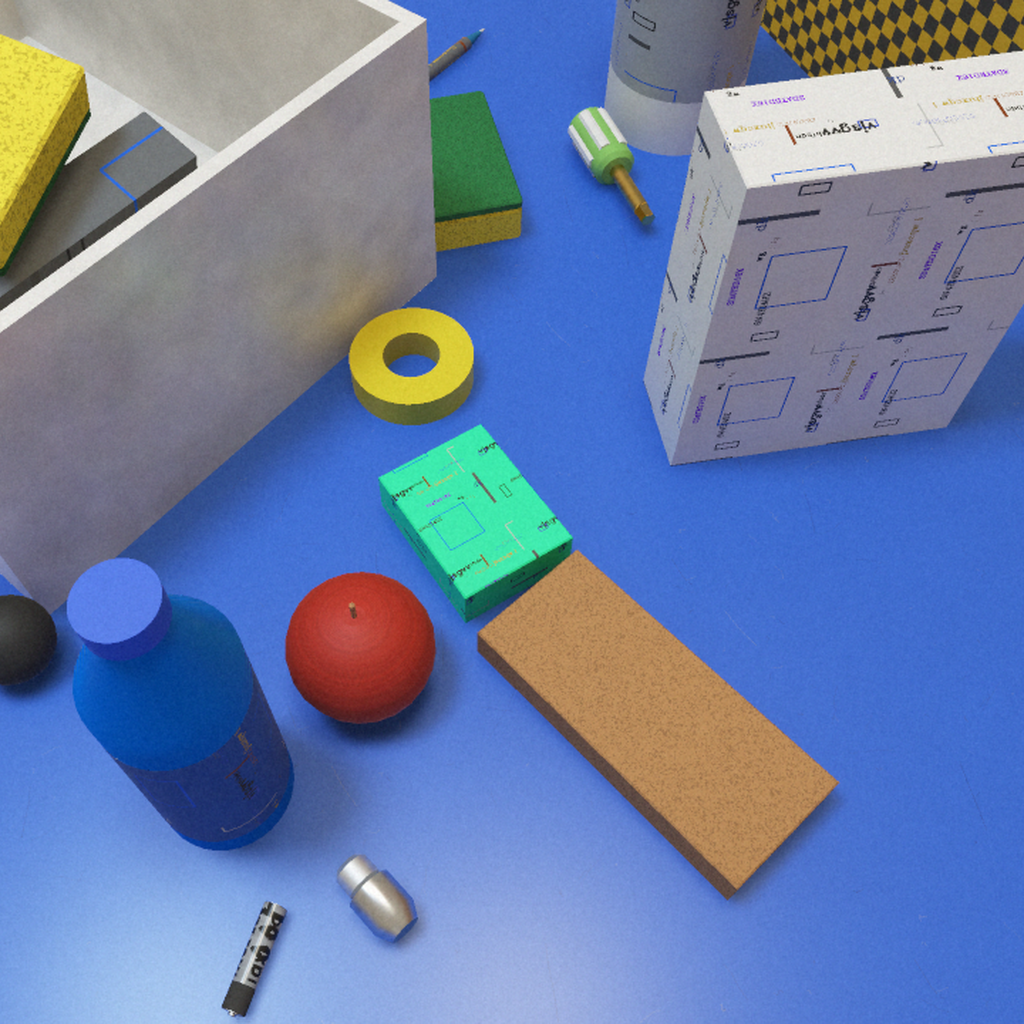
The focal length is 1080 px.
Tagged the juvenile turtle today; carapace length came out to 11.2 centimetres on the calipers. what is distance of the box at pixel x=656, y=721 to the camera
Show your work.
True size ≈ 7.0 cm
Endpoints: (599, 769), (705, 663)
Apparent size = √((705 - 599)² + (769 - 663)²) = 150 px
Depth = focal length × true size / apparent size = 1080 × 7.0 / 150 = 50.4 cm
